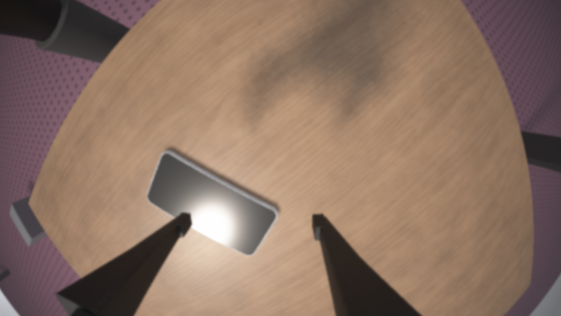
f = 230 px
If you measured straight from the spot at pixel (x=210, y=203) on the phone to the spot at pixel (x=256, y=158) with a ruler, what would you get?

approximately 0.068 metres

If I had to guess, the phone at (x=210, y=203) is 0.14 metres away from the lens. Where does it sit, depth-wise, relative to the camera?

approximately 0.233 metres

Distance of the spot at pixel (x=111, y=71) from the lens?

approximately 0.21 metres

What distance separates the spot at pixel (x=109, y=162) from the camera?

approximately 0.23 metres

